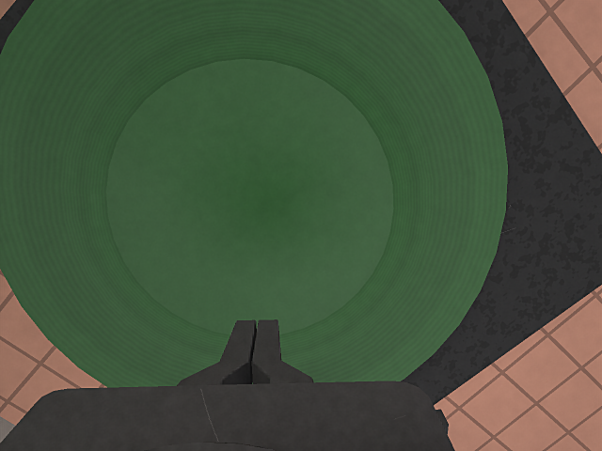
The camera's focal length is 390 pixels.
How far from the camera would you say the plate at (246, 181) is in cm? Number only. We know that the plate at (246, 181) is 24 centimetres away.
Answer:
24
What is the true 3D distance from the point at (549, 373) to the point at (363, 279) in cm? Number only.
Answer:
17.4
